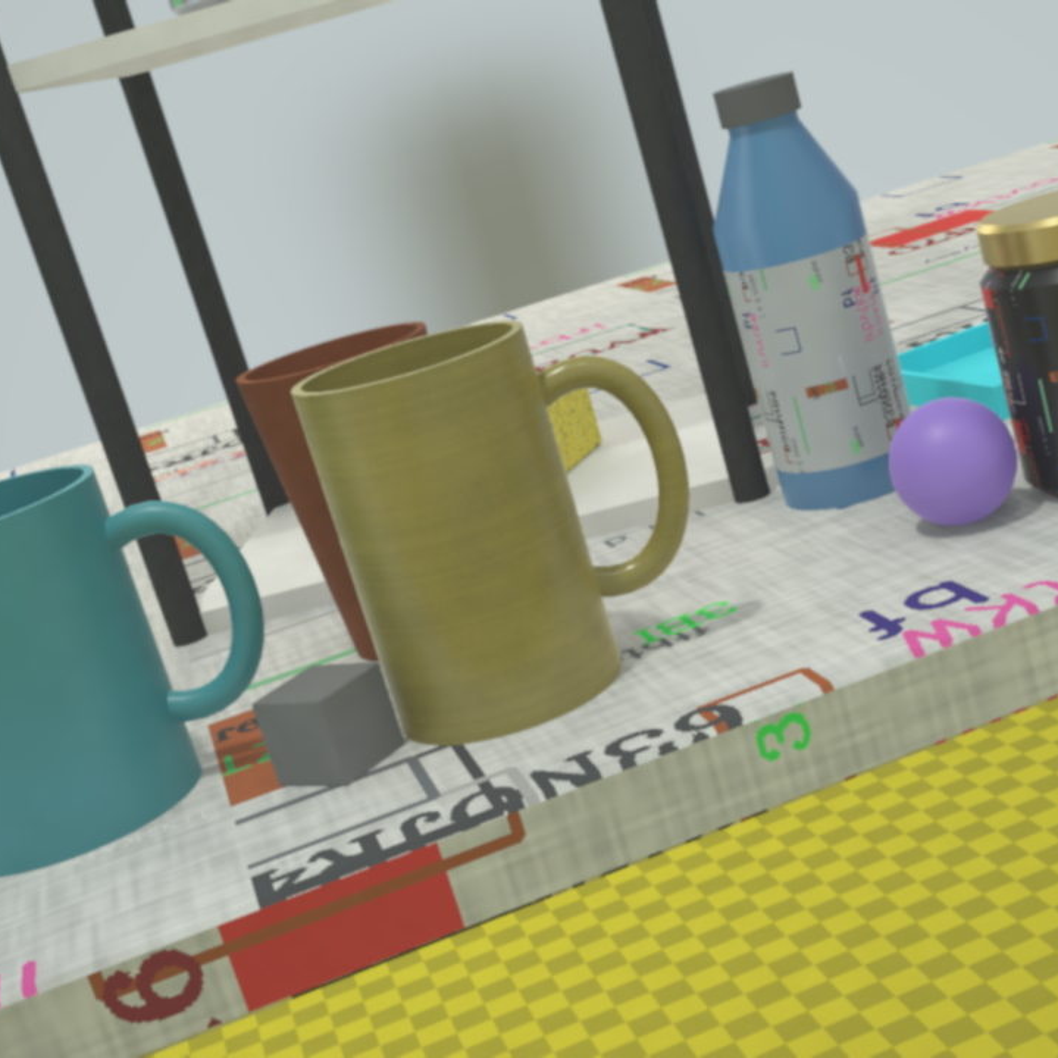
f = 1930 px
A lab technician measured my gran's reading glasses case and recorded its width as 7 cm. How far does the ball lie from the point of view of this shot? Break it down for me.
Physical size: about 4.1 cm
Endpoints: (889, 462), (1016, 462)
Size in the image = 1016 - 889 = 127 px
Distance = focal length * physical size / size in the image = 1930 * 4.1 / 127 = 62.3 cm
